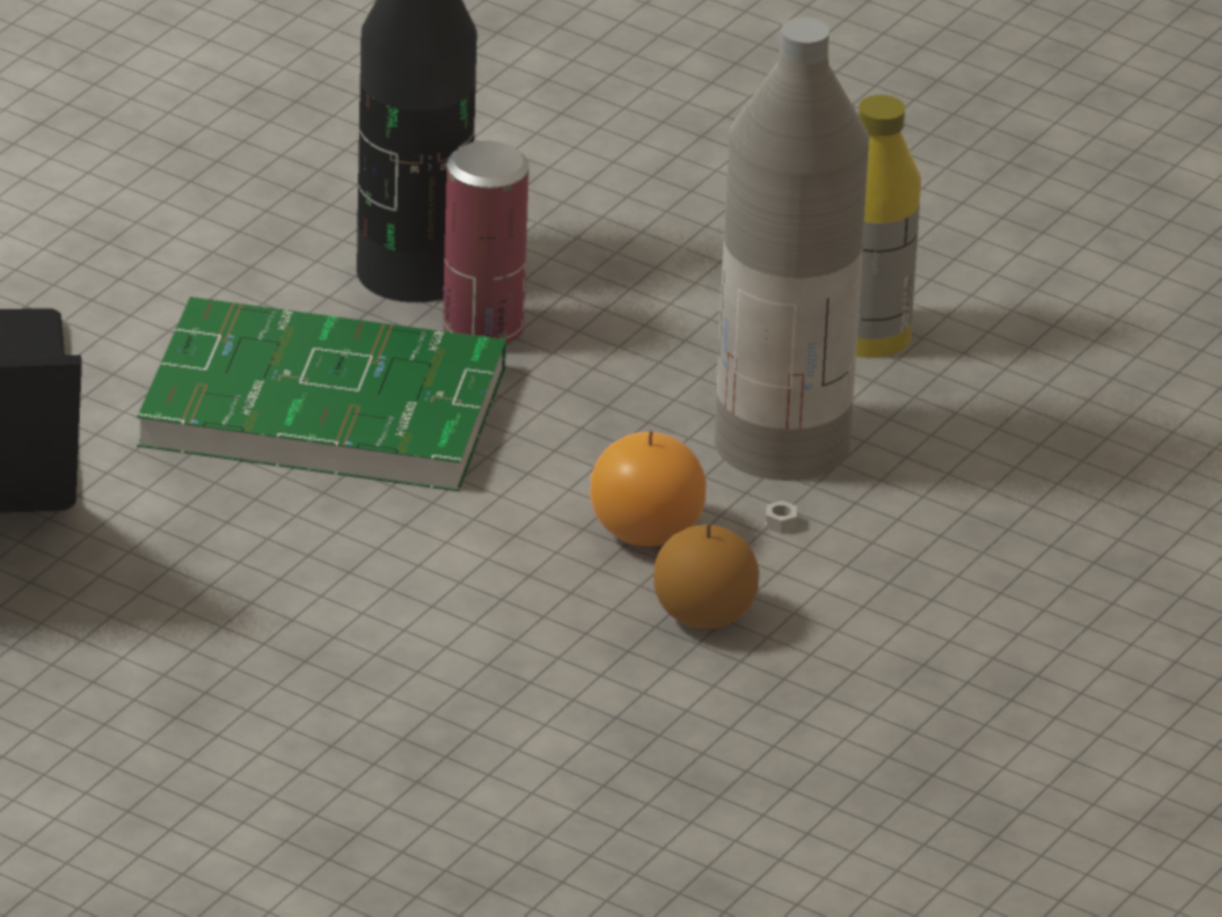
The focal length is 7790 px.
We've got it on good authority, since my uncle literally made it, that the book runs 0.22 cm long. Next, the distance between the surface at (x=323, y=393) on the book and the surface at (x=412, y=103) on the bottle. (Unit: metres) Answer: Around 0.2 m
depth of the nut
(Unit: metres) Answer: Around 4.93 m
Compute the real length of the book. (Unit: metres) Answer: 0.22 cm can't be right. It looks like about 0.22 m.
